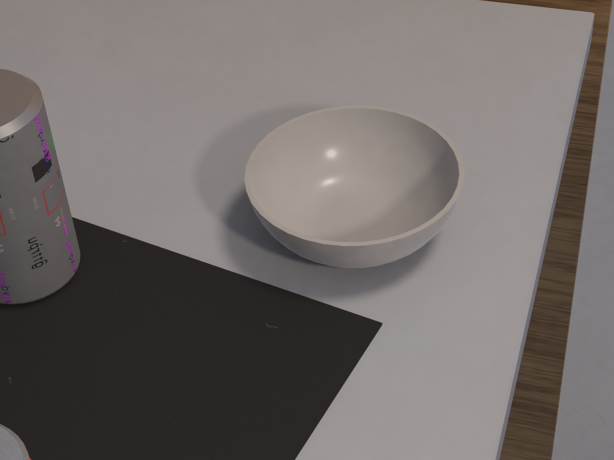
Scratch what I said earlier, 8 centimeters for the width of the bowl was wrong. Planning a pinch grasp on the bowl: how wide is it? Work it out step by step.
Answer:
Distance ≈ 69.6 cm
Opposite edges: (245, 186), (462, 186)
Size in the image = 462 − 245 = 217 px
Focal length ≈ 1230 px
Real size = distance × size in the image ÷ focal length = 69.6 × 217 ÷ 1230 = 12.3 cm
